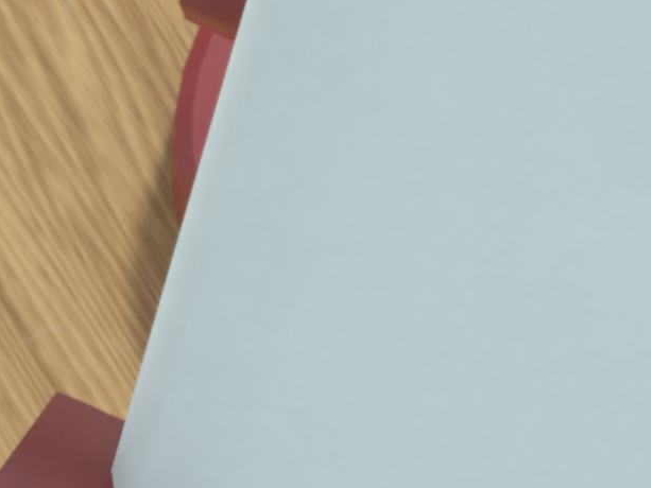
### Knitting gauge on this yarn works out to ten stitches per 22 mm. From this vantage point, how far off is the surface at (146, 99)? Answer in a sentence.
It's roughly 802 mm from the lens.

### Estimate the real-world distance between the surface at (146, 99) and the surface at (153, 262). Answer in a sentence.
It comes to 42 mm.

